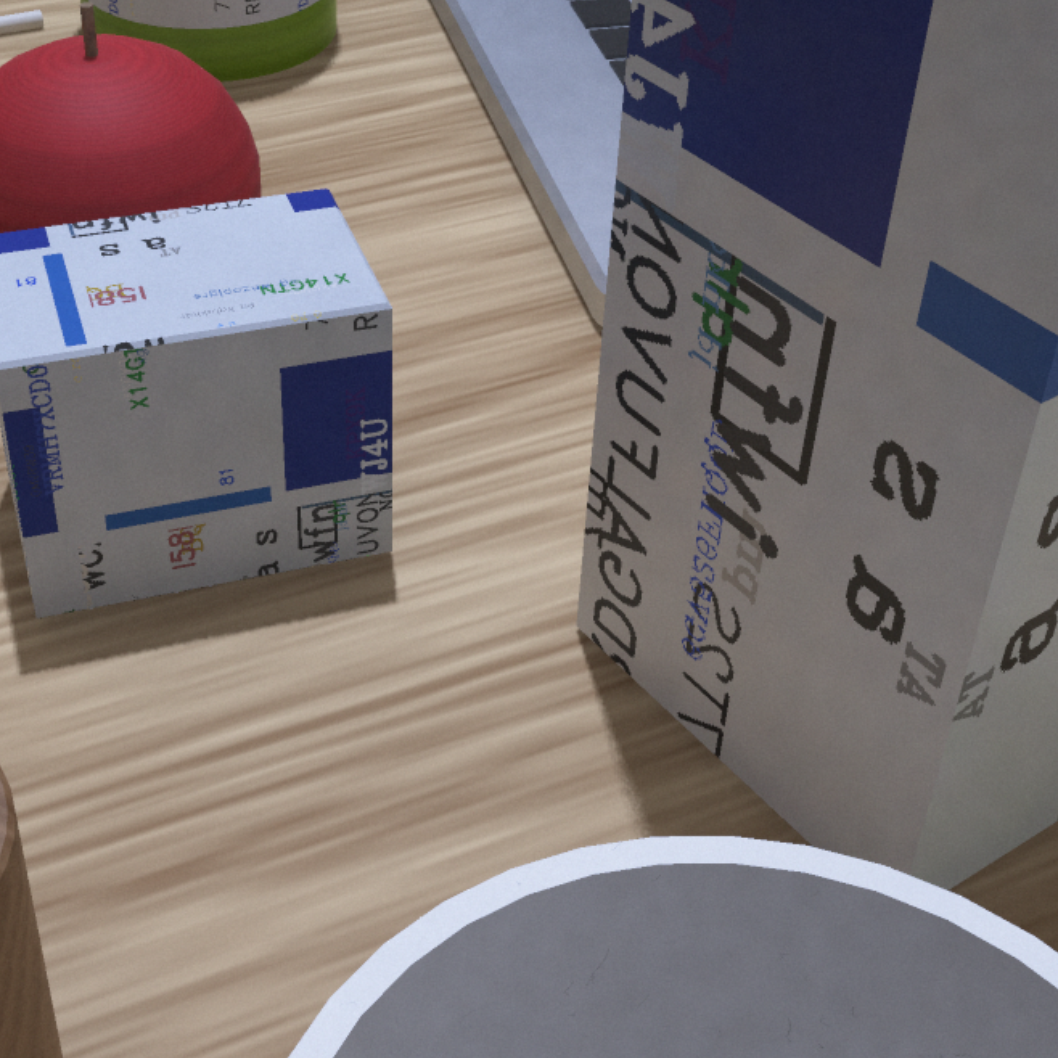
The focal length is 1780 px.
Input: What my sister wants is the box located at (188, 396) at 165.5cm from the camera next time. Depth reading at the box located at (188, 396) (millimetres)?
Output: 285
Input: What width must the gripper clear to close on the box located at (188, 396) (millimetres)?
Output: 64
